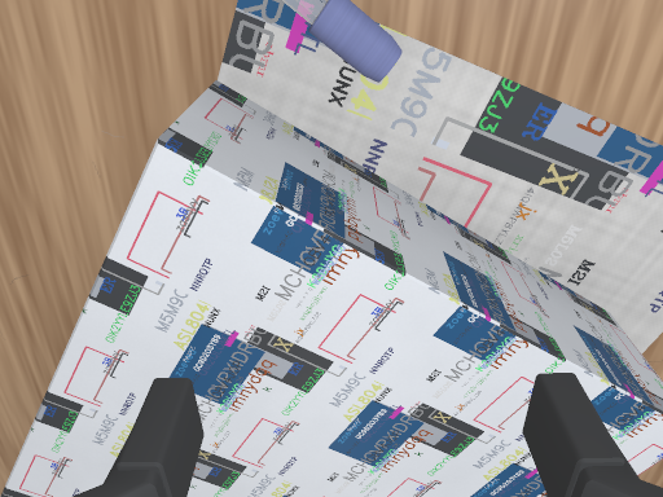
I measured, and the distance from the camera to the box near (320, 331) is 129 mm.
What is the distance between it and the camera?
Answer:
The camera is 129 mm from the box near (320, 331).
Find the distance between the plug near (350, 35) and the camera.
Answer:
137 mm.
